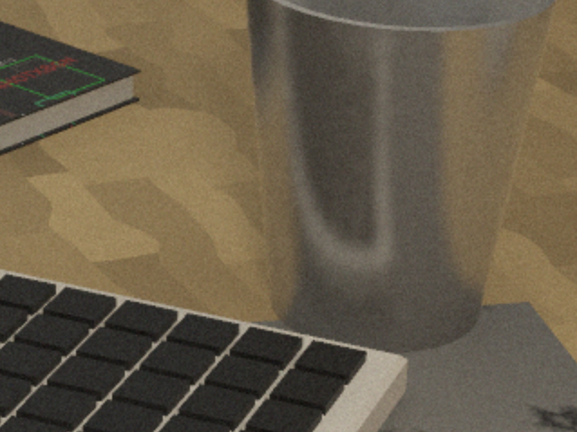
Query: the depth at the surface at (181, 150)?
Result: Around 88.2 centimeters.
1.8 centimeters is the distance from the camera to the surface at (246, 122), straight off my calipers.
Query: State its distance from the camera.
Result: I think there's been a mix-up: it looks like 90.9 centimeters, not 1.8 centimeters.
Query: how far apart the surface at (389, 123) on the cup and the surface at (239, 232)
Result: Around 12.5 centimeters.
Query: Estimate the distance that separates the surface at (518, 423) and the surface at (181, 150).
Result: Around 21 centimeters.
